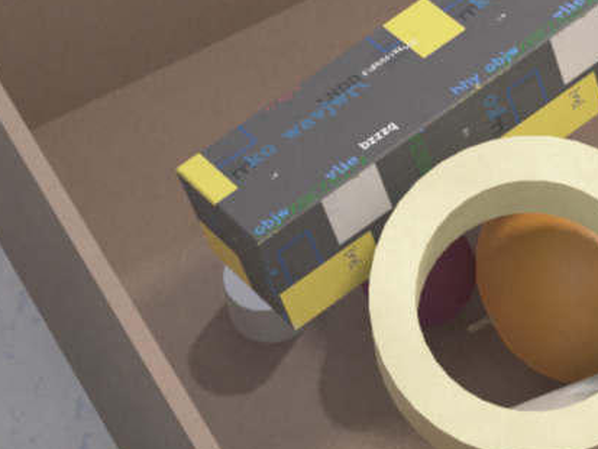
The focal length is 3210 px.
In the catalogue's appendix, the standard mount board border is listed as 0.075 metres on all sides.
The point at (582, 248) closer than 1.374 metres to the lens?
Yes.

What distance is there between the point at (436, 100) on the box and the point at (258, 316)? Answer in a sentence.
The Euclidean distance from the point at (436, 100) on the box to the point at (258, 316) measures 0.153 metres.

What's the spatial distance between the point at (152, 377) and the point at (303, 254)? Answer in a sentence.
Measured point to point, the point at (152, 377) and the point at (303, 254) are 0.083 metres apart.

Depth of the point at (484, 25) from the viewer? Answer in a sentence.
The camera sees the point at (484, 25) at a depth of 1.073 metres.

